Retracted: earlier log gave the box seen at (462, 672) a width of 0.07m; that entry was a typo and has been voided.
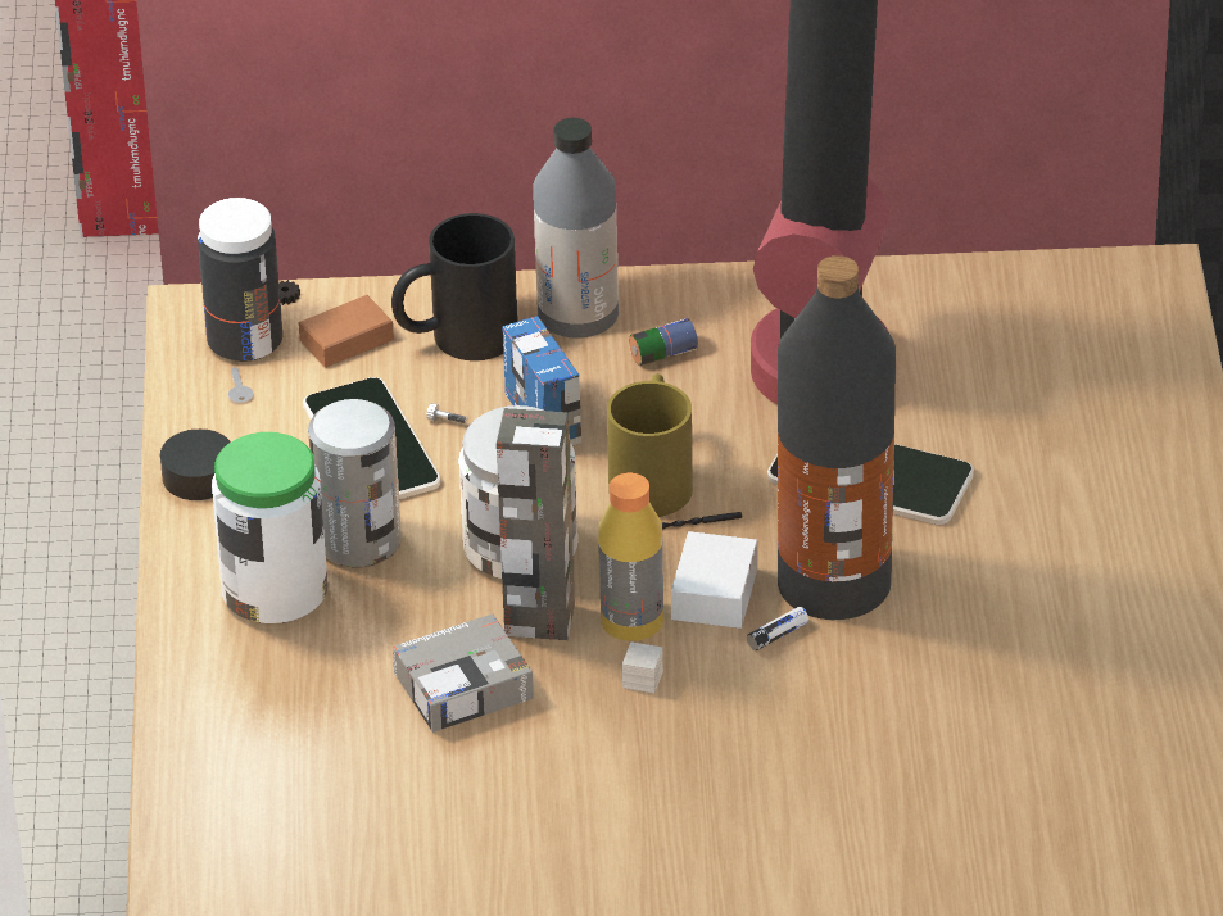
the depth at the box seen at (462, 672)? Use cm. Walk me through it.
Actual size: about 9.0 cm
Opposite edges: (407, 691), (519, 653)
Size in the image = sqrt((519 - 407)^2 + (691 - 653)^2) = 118 px
Focal length: about 5430 px
Depth = focal length * actual size / size in the image = 5430 * 9.0 / 118 = 414.2 cm
